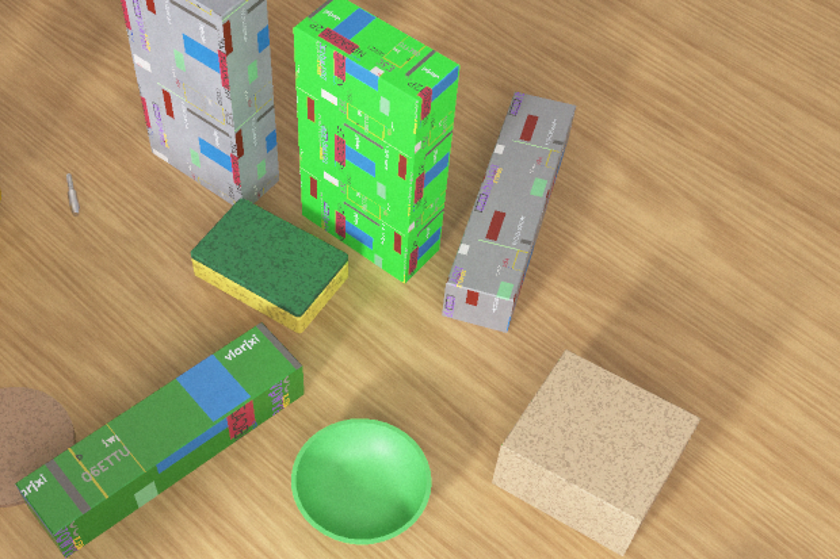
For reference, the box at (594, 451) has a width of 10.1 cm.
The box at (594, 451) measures 10.1 cm across.
